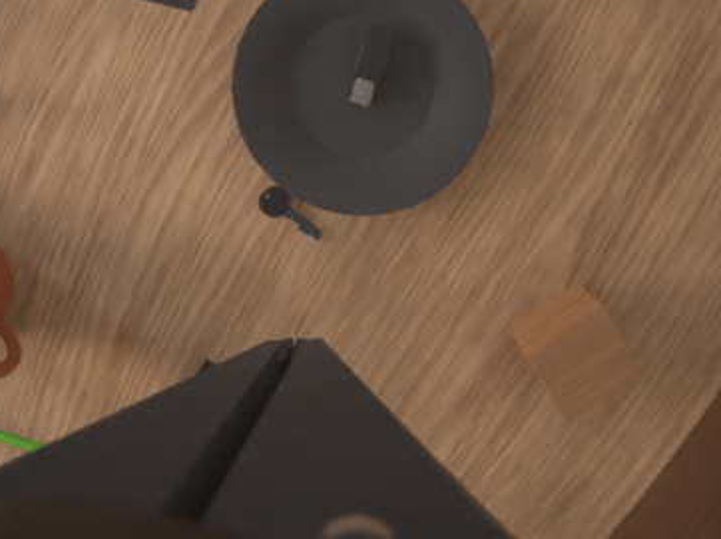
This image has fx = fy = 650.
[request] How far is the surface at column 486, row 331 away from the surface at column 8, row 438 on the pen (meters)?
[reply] about 0.365 m
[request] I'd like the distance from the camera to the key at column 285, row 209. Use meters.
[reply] about 0.404 m
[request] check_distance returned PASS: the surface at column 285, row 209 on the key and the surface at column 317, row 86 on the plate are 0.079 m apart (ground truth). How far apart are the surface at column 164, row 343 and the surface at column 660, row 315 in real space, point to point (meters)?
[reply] about 0.344 m
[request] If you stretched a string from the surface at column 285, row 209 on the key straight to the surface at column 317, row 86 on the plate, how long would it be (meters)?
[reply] 0.079 m
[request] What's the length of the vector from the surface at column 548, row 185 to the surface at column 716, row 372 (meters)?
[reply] about 0.201 m
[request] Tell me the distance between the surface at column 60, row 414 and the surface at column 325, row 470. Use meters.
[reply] about 0.447 m
